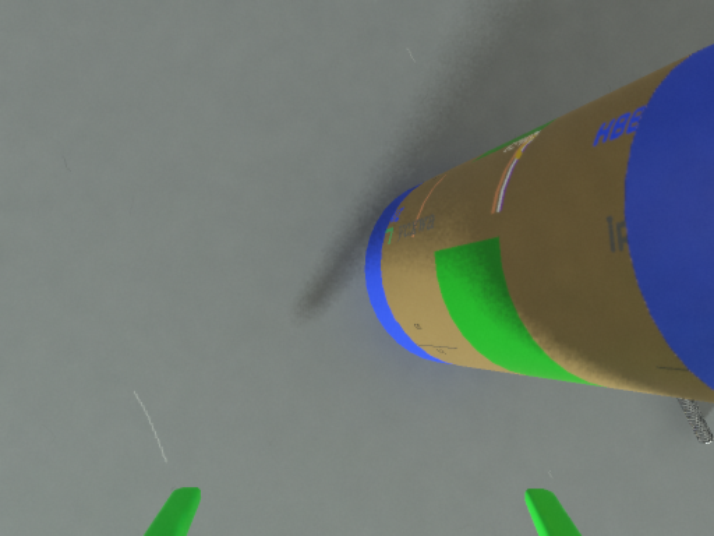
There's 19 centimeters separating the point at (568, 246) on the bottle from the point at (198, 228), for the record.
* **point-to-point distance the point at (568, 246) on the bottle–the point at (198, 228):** 19 centimeters.
